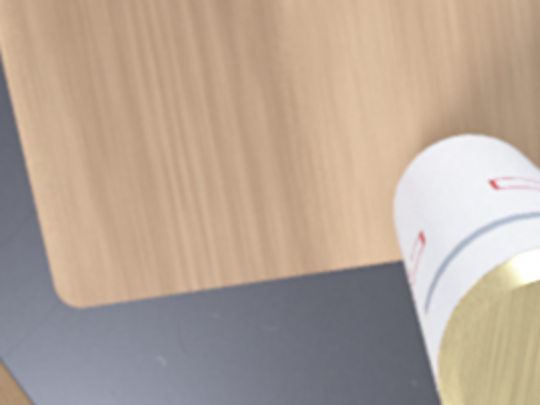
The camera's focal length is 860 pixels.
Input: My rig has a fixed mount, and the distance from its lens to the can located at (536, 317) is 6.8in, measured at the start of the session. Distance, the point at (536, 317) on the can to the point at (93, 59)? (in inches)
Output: 7.3
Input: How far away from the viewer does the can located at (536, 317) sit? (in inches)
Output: 6.8
